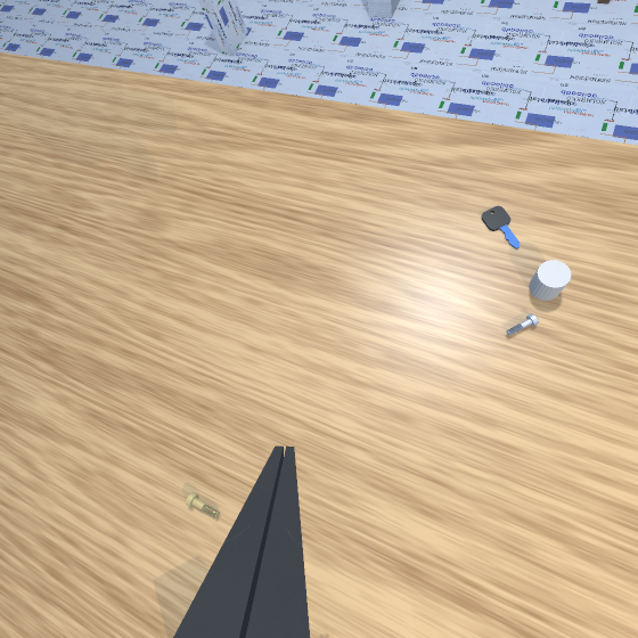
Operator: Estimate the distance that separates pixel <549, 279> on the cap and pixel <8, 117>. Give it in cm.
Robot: 70.7
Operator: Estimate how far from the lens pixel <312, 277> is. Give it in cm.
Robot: 39.7
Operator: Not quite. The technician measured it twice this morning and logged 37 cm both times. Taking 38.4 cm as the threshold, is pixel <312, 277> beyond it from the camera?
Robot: Nope.
